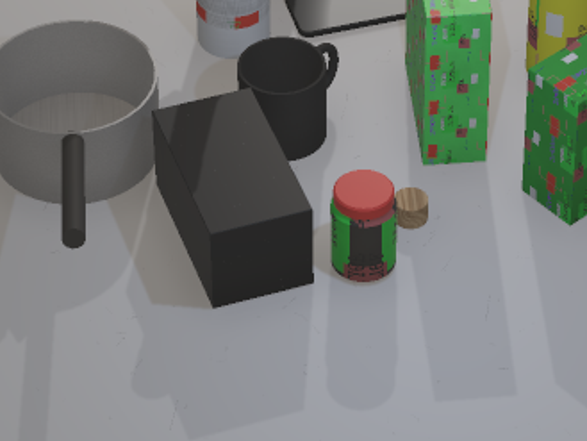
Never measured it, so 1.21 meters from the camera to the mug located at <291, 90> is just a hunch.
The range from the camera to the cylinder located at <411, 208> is 2.86 meters.
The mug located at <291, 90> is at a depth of 2.99 meters.
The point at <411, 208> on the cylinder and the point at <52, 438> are 0.43 meters apart.
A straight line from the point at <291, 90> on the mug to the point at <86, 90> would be 0.21 meters long.
